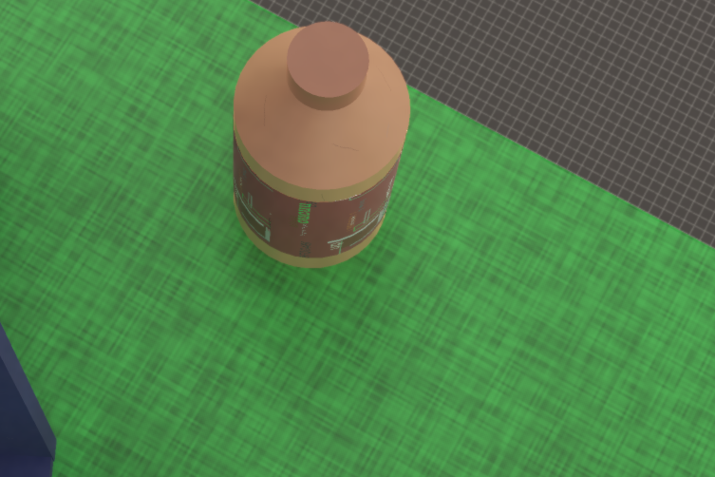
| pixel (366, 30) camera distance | 147.5 cm |
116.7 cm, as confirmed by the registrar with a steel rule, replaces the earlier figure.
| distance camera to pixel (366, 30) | 116.7 cm |
